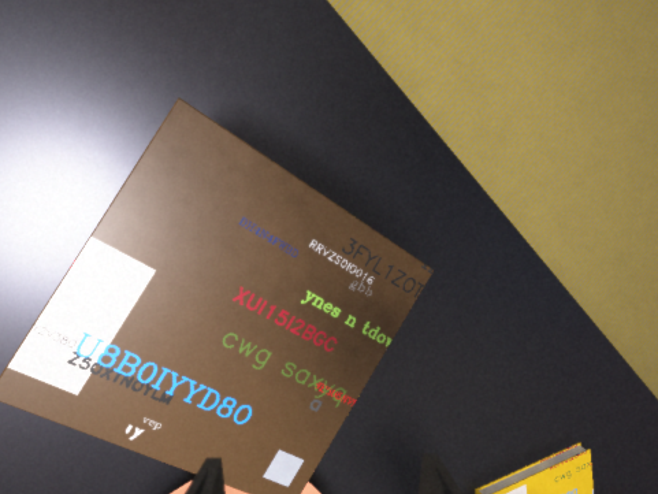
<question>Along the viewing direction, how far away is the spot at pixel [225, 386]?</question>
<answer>around 21.5 centimetres</answer>
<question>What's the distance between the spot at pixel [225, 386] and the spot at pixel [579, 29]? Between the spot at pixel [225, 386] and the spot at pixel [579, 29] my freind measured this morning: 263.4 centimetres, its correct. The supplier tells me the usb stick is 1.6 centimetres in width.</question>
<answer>263.4 centimetres</answer>
